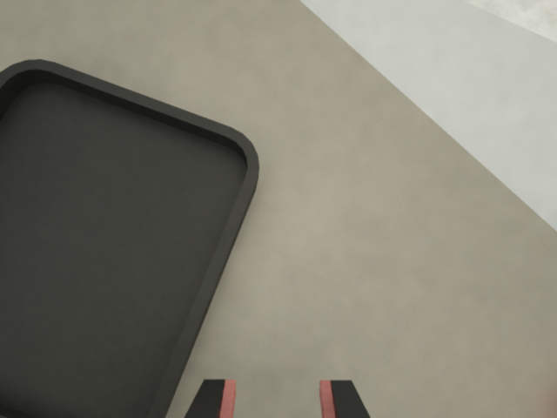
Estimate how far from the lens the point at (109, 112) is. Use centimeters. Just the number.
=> 18.6
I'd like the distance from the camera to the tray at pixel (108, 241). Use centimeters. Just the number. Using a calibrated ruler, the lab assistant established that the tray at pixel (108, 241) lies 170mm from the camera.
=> 17
